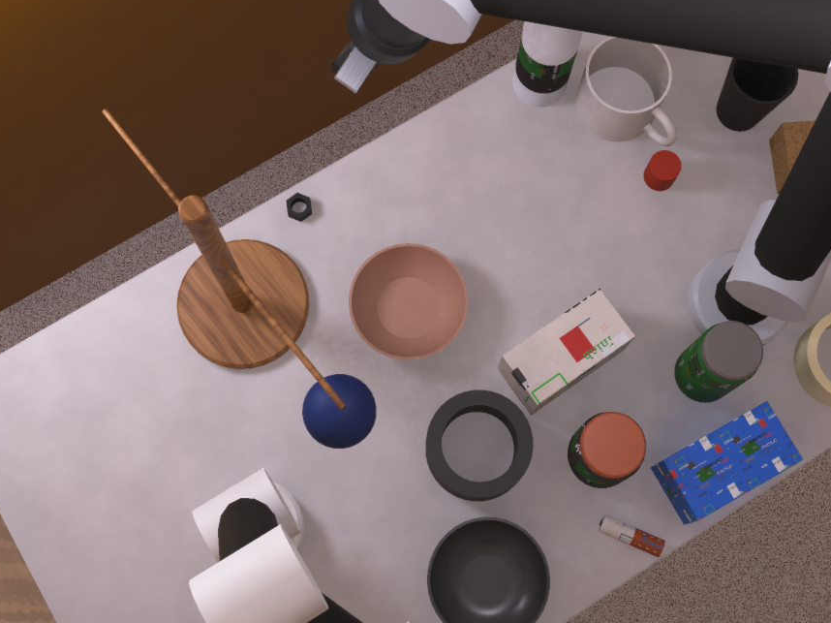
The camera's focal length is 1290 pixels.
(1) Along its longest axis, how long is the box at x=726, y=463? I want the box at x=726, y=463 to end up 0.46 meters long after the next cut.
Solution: ~0.13 meters
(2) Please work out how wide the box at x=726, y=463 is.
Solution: ~0.07 meters
